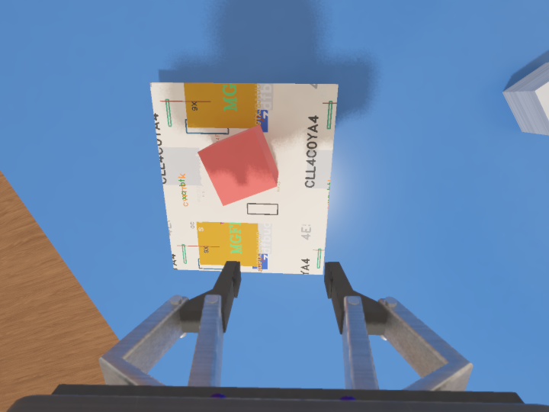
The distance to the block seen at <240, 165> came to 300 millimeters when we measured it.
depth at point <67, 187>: 437 millimeters
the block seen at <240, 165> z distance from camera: 300 millimeters
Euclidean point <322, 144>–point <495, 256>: 335 millimeters
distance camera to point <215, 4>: 345 millimeters
